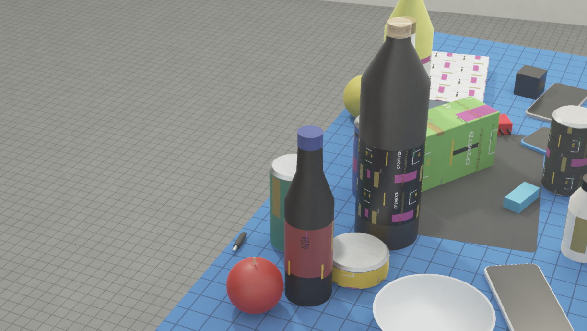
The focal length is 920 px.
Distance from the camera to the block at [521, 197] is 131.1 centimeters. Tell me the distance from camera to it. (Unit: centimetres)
131.1 centimeters

